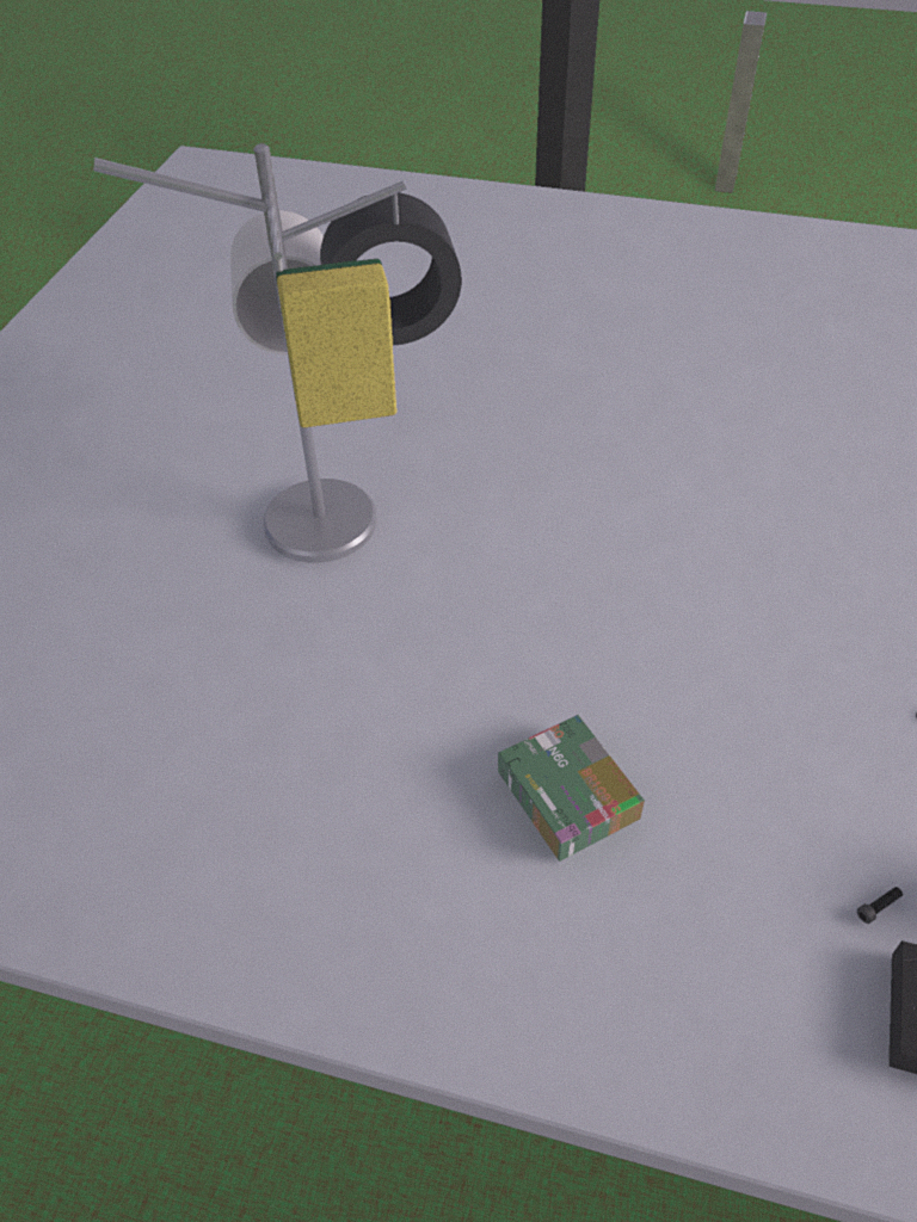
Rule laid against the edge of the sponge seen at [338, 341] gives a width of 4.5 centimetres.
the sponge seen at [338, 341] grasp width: 4.5 centimetres
